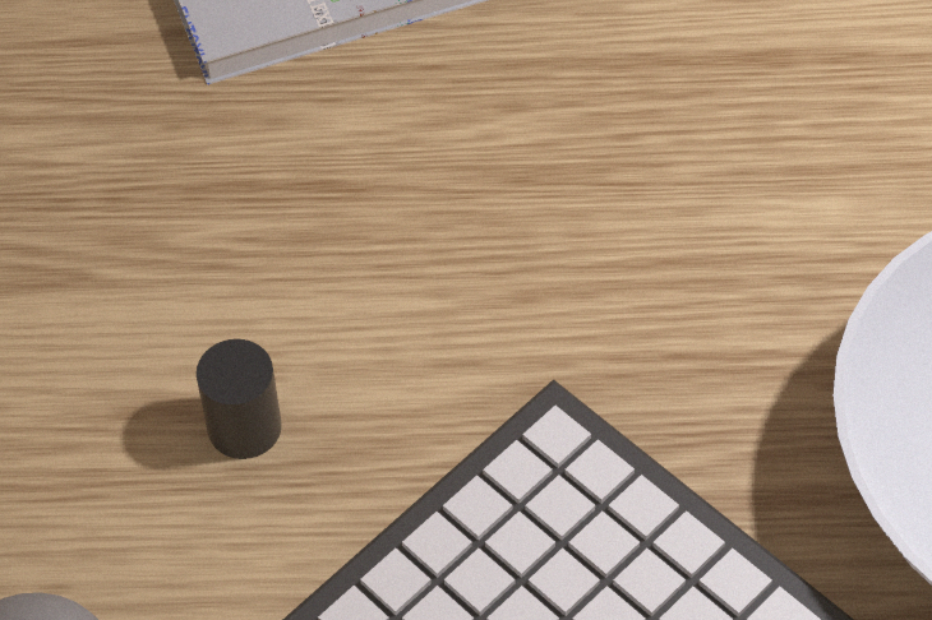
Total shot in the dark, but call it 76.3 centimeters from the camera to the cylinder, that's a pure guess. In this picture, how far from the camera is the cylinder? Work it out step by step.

Physical span ≈ 4.3 cm
Edges: (229, 339), (248, 456)
Apparent span = √((248 - 229)² + (456 - 339)²) = 119 px
Focal length ≈ 2220 px
Depth = focal length × physical span / apparent span = 2220 × 4.3 / 119 = 80.2 cm
